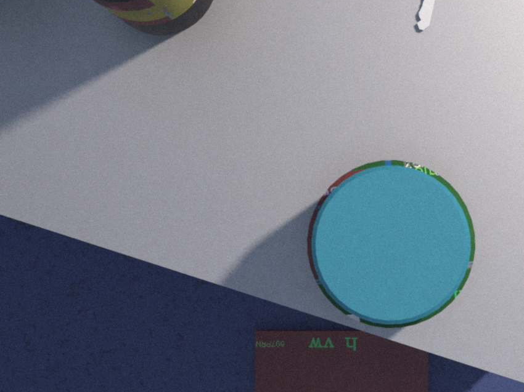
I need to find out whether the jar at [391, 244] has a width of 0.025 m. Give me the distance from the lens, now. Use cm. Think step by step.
Physical size ~ 7.8 cm
Edges: (311, 217), (470, 270)
Apparent size = sqrt((470 - 311)**2 + (270 - 217)**2) = 168 px
Focal length ~ 1370 px
Distance from the camera = focal length * physical size / apparent size = 1370 * 7.8 / 168 = 63.6 cm
